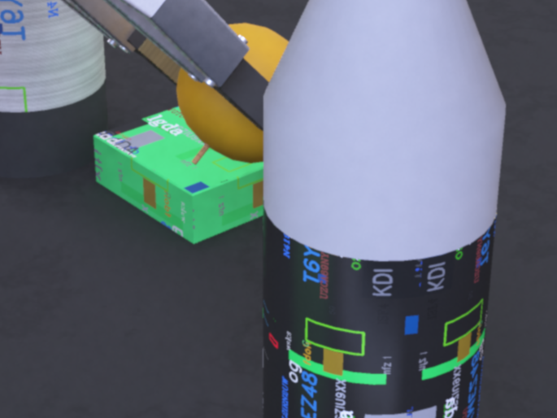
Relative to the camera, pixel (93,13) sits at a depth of 63.5 centimetres.
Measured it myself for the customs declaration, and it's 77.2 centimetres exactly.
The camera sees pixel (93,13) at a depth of 77.2 centimetres.
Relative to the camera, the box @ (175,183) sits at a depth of 89.6 centimetres.
